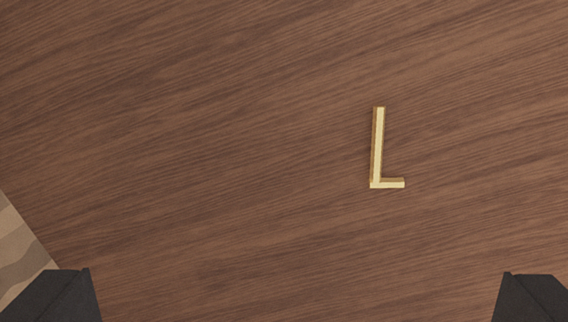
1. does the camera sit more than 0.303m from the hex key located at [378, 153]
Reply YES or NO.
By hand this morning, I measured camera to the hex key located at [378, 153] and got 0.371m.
YES
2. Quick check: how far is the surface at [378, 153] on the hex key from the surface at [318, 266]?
about 0.169m
